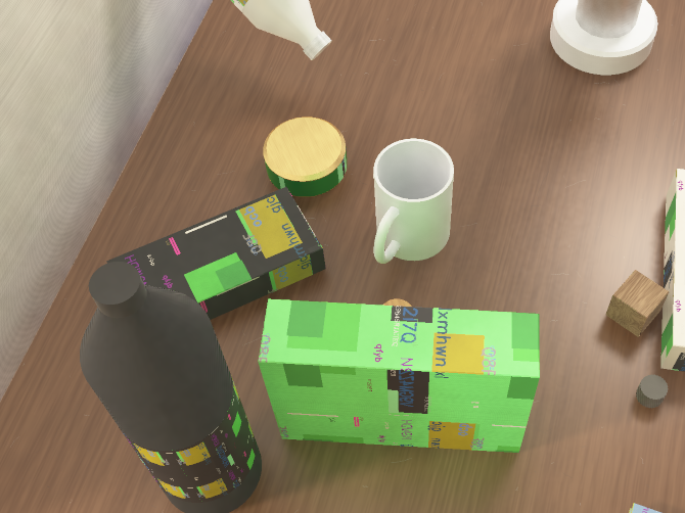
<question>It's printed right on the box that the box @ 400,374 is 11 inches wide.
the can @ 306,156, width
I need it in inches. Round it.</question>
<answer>4 inches wide.</answer>
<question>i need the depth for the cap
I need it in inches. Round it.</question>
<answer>44 inches.</answer>
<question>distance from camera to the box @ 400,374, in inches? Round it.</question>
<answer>The camera is 37 inches from the box @ 400,374.</answer>
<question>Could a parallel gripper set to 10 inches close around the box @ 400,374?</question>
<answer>no</answer>
